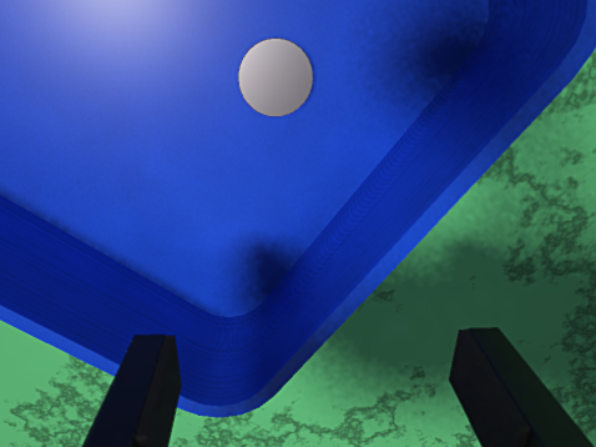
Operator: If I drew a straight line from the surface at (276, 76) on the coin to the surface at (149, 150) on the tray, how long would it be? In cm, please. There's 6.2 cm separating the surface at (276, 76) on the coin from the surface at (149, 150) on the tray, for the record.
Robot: 6.2 cm
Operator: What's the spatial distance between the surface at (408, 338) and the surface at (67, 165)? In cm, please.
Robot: about 18.9 cm
